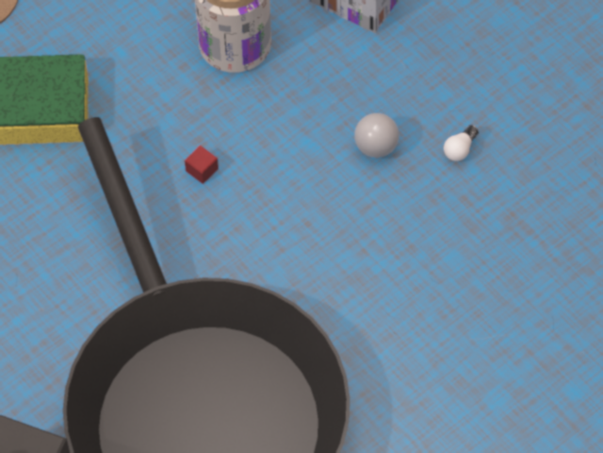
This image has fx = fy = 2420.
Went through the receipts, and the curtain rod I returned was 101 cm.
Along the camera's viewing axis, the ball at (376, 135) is 216 cm out.
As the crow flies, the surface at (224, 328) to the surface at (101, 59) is 31 cm.
